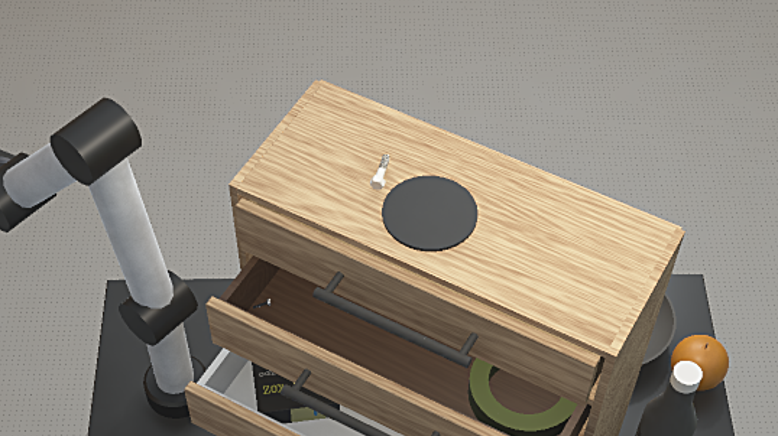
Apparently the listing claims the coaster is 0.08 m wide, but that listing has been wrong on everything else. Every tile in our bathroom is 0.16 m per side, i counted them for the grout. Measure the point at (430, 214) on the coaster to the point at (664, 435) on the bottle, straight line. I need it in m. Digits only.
0.39
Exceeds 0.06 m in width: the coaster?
yes
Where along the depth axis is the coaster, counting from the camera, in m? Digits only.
1.2
